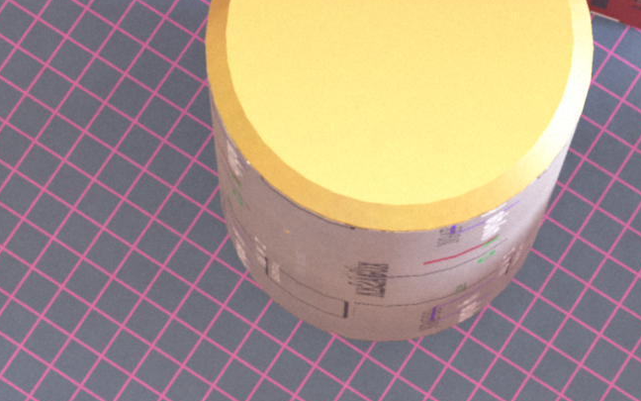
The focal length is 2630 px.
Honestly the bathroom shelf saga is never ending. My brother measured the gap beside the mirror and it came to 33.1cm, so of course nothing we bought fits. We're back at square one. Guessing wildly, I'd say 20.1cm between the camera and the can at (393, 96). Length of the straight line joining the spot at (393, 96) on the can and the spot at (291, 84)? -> 1.9cm
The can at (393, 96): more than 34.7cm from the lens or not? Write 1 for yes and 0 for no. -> 1
